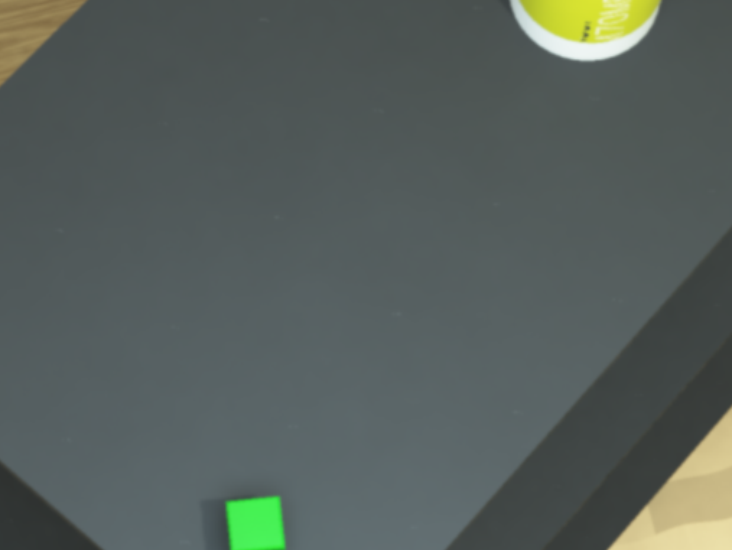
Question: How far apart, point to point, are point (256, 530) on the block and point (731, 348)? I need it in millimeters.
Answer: 642

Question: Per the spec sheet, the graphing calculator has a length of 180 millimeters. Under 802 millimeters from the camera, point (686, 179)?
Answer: No.

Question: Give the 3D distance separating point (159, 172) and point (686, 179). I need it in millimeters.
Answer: 208

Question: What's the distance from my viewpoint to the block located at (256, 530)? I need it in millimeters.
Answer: 1037

